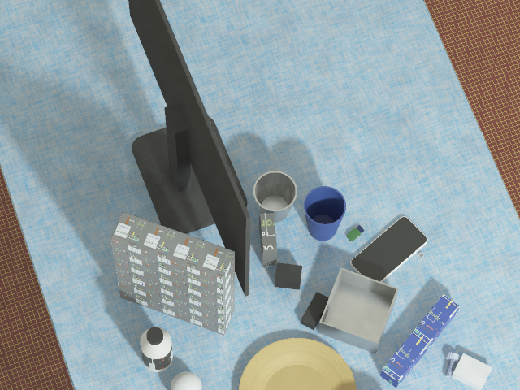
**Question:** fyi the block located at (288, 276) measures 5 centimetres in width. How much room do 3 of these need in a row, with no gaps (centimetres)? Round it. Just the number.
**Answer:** 15

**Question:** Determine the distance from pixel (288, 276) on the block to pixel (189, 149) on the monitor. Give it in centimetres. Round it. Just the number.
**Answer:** 32

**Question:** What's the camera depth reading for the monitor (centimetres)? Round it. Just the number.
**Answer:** 377

